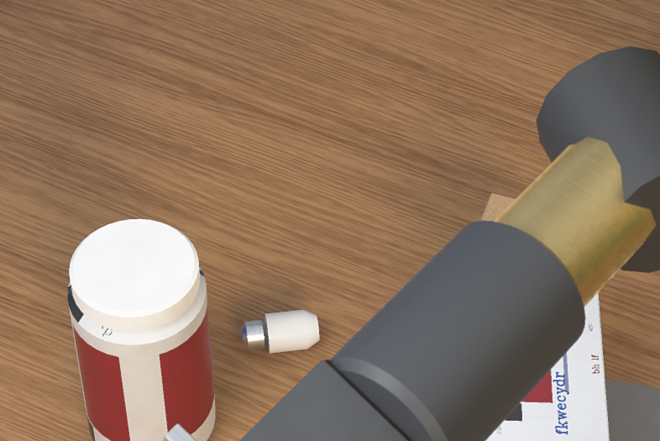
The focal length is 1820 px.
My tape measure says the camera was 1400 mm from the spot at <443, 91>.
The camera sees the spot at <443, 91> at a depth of 1400 mm.
